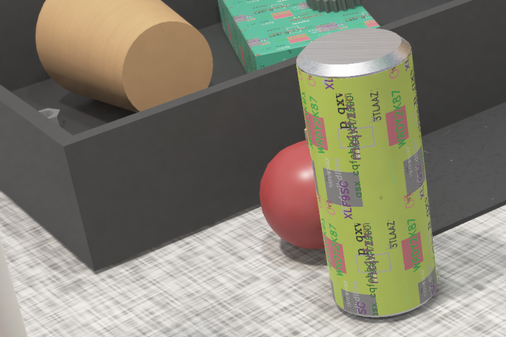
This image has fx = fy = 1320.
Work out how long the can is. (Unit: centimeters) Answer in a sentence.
Along its longest axis, the can measures 14 centimetres.

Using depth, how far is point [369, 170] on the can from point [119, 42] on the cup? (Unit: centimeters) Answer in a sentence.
Point [369, 170] on the can and point [119, 42] on the cup are 28.4 centimetres apart.

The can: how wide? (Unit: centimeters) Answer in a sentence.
In reality, the can is 5.2 centimetres wide.

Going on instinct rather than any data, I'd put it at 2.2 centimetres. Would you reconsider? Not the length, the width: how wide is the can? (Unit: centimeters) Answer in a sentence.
For the can, the width is 5.2 centimetres.

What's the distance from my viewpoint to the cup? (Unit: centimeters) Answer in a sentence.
Along the camera's viewing axis, the cup is 82.2 centimetres out.

